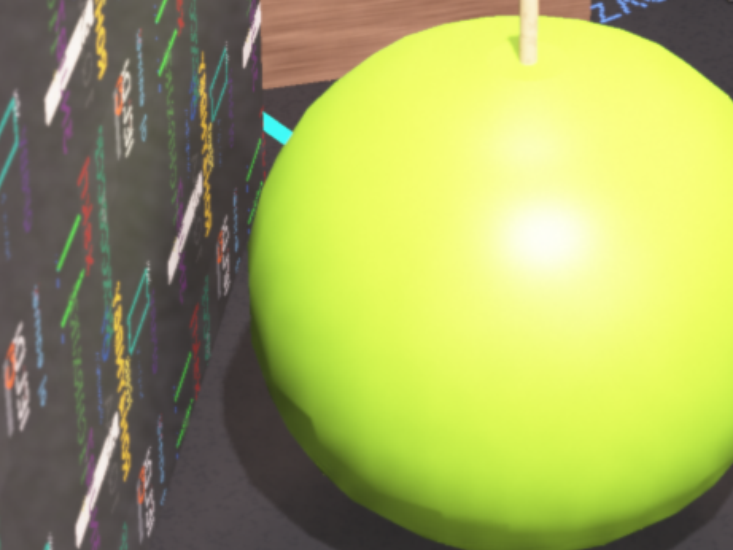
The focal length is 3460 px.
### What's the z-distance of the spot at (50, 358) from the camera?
16.2 in.

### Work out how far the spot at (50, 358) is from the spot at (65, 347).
0.3 in.

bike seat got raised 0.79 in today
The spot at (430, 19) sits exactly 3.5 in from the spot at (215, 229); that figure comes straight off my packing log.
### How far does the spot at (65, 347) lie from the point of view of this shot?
16.5 in.

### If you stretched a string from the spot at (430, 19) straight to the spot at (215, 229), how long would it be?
3.5 in.

